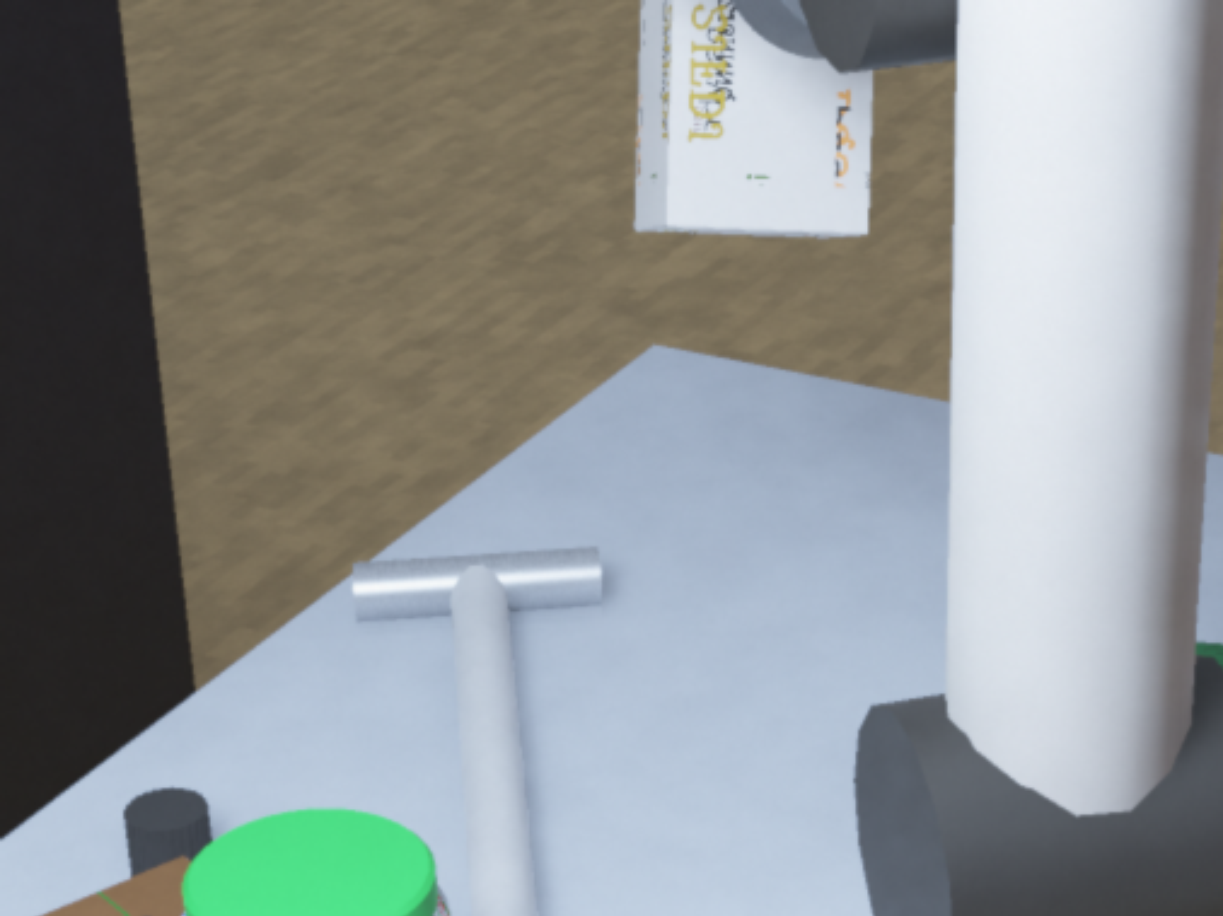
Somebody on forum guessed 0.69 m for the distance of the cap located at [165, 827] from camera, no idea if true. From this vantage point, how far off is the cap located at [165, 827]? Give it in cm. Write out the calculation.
True span ~ 3.2 cm
Endpoints: (125, 835), (209, 824)
Apparent span = sqrt((209 - 125)**2 + (835 - 824)**2) = 85 px
Focal length ~ 3390 px
Depth = focal length * true span / apparent span = 3390 * 3.2 / 85 = 127.6 cm
